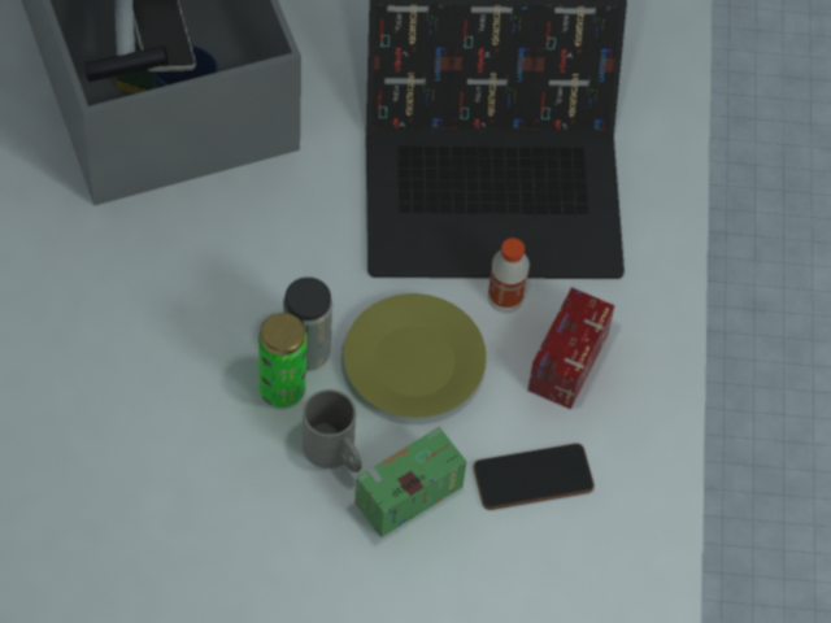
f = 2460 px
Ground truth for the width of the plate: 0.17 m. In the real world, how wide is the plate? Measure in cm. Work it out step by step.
Real span = 17.0 cm (from the question)
There's nothing to calculate: the width is 17.0 cm.
